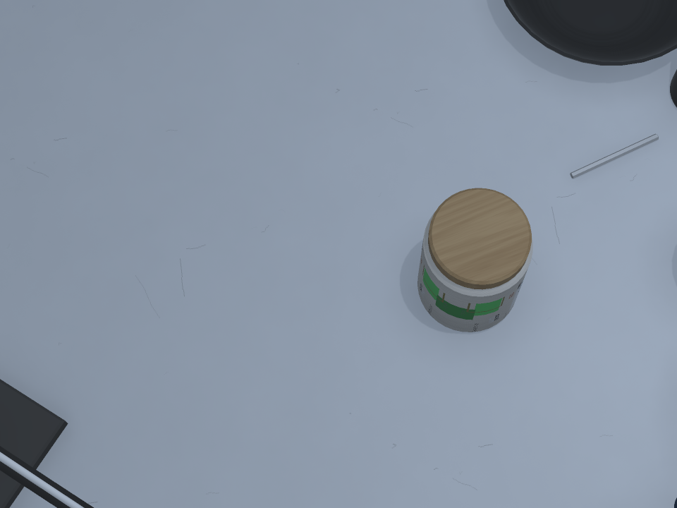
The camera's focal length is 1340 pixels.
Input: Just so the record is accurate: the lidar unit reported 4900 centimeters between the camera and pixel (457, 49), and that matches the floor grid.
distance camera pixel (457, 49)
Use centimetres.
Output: Roughly 112.1 centimeters. The 4900 centimeters figure must have the wrong number or unit.
